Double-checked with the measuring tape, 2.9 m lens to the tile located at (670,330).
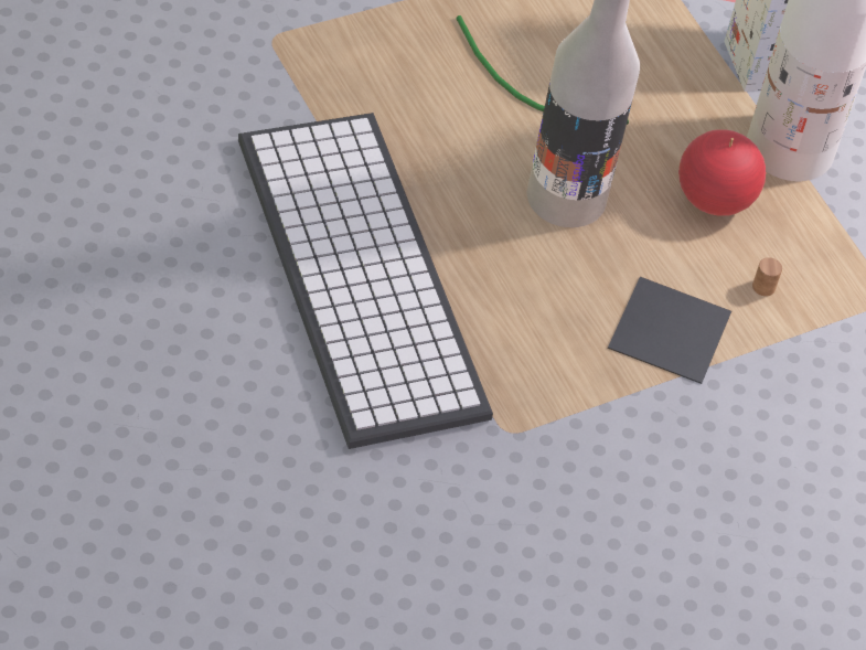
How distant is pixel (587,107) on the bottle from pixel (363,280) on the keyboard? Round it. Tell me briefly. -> Straight line: 0.3 m.
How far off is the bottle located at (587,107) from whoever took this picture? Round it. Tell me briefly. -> 2.8 m from the camera.
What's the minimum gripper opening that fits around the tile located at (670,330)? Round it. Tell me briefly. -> 0.1 m
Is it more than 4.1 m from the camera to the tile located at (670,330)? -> No
